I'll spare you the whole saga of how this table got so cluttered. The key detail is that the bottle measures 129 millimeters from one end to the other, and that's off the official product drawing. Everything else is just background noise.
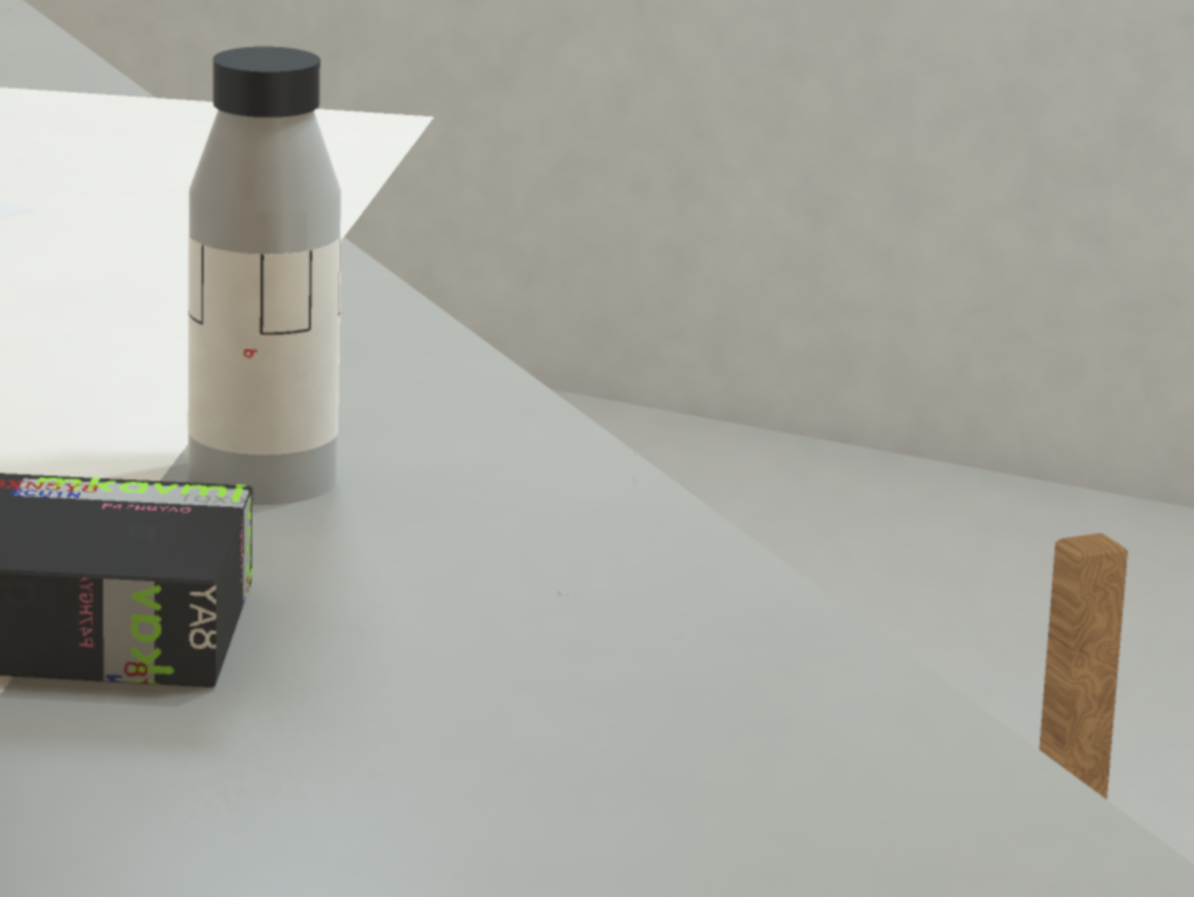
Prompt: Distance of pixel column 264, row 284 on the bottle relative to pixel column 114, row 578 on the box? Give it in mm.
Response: 139 millimeters.

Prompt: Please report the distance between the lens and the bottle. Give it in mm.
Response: 1025 millimeters.

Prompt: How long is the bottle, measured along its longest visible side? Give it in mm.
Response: 129 millimeters.

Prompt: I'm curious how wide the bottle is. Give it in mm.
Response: 43 millimeters.

